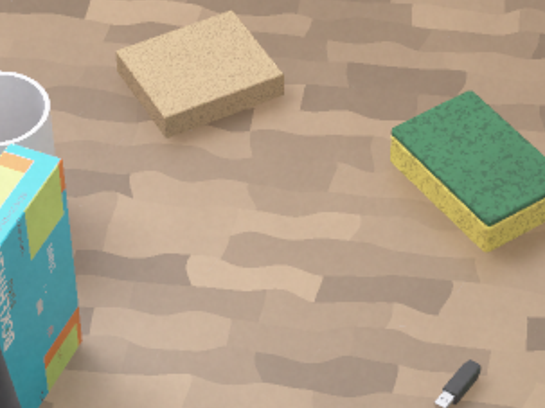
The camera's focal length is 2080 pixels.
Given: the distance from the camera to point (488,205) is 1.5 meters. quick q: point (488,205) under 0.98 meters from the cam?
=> No.
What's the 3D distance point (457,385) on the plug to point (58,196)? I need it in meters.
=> 0.3
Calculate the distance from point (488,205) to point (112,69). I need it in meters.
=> 0.34
